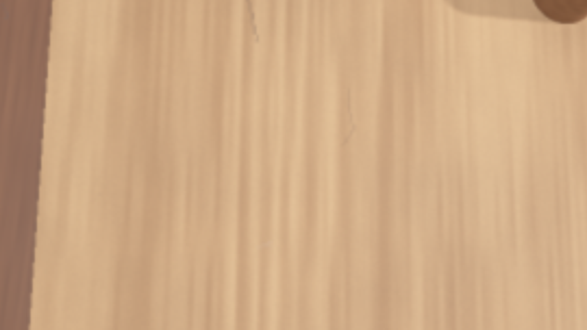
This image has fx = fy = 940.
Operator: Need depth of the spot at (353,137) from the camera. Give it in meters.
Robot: 0.22 metres.
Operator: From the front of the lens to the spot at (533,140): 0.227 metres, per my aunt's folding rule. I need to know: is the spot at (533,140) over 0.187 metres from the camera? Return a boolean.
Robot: True
